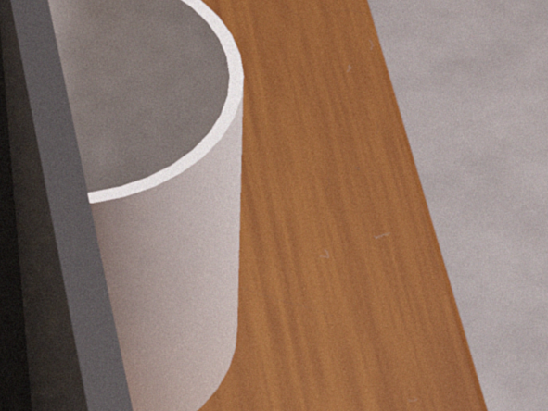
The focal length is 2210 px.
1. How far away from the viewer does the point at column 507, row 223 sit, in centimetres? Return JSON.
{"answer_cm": 158.4}
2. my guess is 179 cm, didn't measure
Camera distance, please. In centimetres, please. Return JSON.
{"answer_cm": 158.4}
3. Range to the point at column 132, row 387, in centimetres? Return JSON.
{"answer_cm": 52.4}
